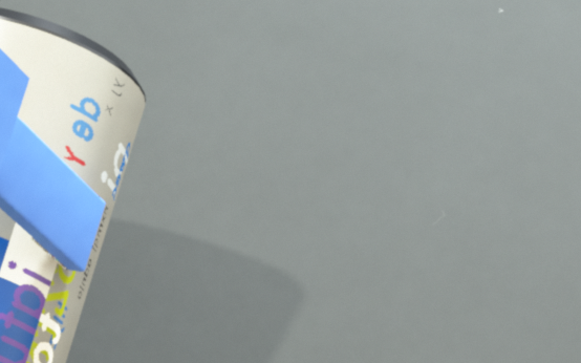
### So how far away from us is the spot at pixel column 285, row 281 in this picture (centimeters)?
83.5 cm.

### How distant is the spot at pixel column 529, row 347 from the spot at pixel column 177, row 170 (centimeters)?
13.3 cm.

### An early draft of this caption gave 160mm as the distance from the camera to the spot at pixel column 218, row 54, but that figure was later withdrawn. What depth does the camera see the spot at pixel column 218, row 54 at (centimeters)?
89.4 cm.

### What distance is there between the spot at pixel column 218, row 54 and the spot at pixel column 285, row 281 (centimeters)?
10 cm.

